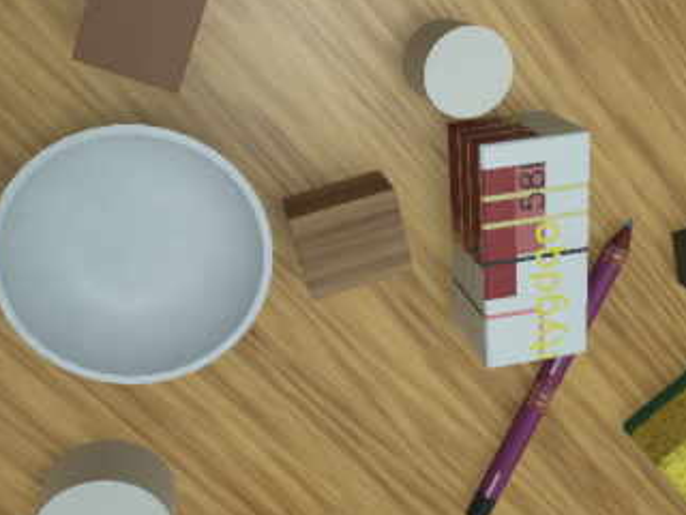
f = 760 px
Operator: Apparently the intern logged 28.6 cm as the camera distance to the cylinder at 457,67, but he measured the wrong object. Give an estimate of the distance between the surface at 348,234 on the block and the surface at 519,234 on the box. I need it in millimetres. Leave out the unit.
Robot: 57
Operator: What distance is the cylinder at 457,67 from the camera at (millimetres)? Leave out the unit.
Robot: 239
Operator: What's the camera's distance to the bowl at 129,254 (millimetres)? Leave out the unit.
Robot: 267
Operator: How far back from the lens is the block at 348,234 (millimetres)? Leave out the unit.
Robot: 259
